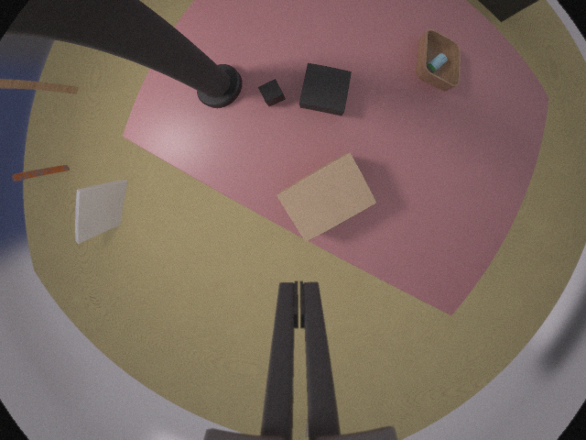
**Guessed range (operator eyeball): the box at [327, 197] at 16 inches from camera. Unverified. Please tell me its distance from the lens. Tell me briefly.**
13 inches from the camera.

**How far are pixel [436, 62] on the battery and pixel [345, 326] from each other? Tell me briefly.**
~65 inches

